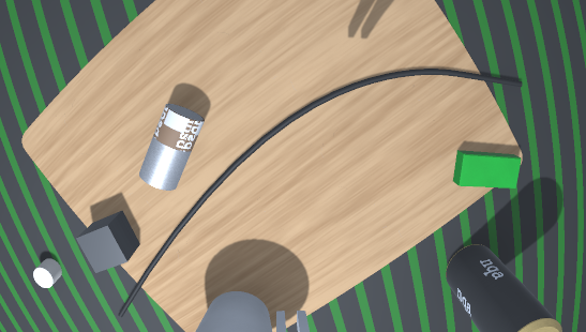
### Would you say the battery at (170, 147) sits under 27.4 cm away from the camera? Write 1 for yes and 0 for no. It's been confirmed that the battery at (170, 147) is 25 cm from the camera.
1.

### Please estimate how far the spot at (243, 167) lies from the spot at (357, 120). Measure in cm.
Straight line: 8.4 cm.

